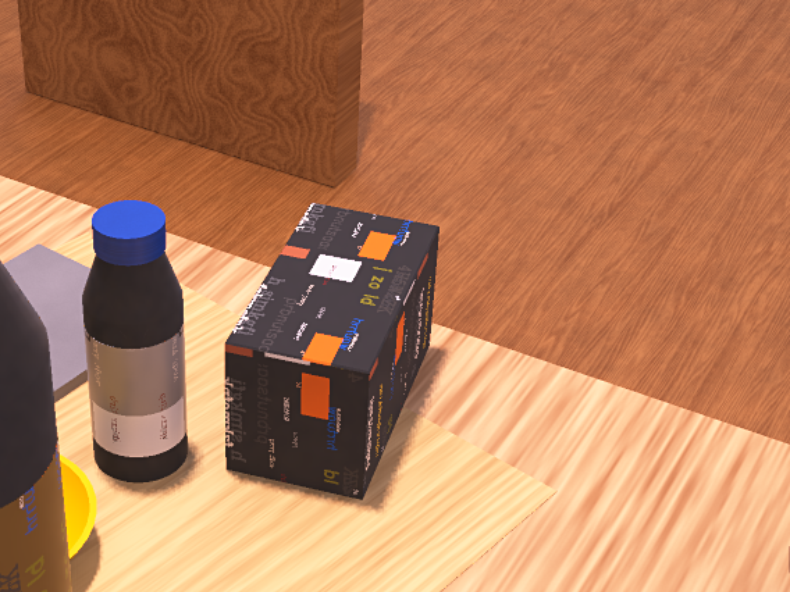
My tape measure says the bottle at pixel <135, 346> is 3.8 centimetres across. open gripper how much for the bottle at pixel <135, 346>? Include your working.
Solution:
Physical size = 3.8 cm (from the question)
There's nothing to calculate: the width is 3.8 cm.
